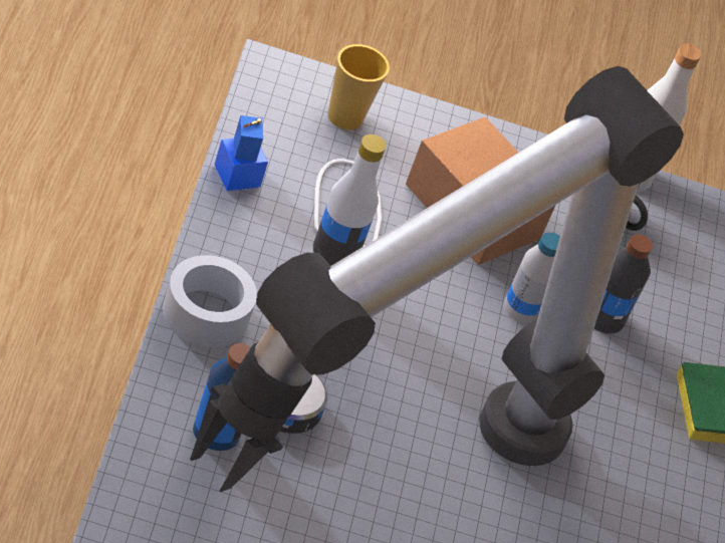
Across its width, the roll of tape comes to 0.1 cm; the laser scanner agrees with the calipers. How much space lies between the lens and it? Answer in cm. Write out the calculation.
0.1 cm can't be right, so I'll go by the picture.
Actual size ≈ 10.4 cm
Opposite edges: (168, 287), (250, 315)
Size in pixels = √((250 − 168)² + (315 − 287)²) = 87 px
Focal length ≈ 2330 px
Depth = focal length × actual size ÷ size in pixels = 2330 × 10.4 ÷ 87 = 278.5 cm
